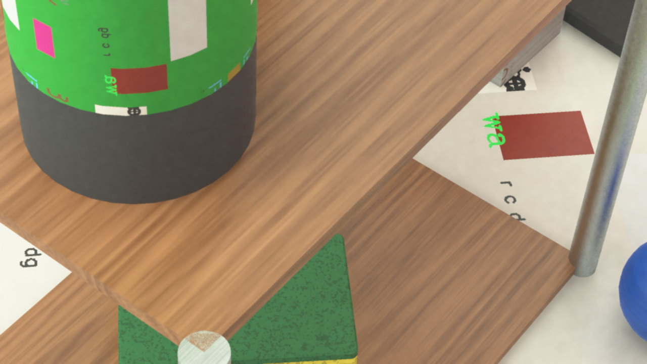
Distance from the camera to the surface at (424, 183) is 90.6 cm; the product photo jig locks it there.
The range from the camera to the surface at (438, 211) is 89.2 cm.
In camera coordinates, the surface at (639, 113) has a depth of 77.4 cm.
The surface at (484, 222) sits 88.8 cm from the camera.
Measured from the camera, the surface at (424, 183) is 90.6 cm away.
